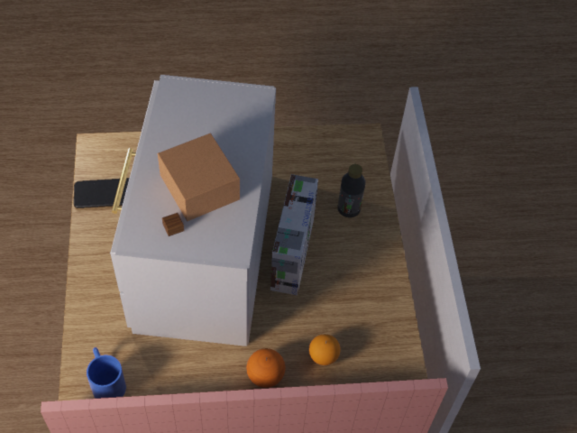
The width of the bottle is 0.05 meters.
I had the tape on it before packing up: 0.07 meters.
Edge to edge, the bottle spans 0.07 meters.
